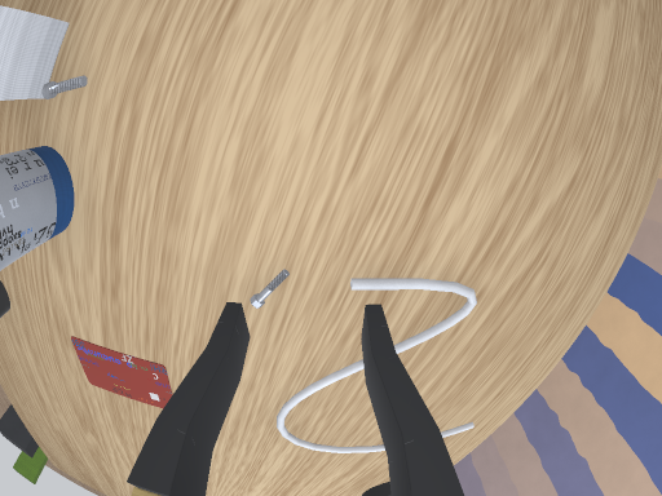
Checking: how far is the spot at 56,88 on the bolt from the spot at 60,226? 7.4 cm.
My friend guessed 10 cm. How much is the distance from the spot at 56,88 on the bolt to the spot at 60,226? 7.4 cm.
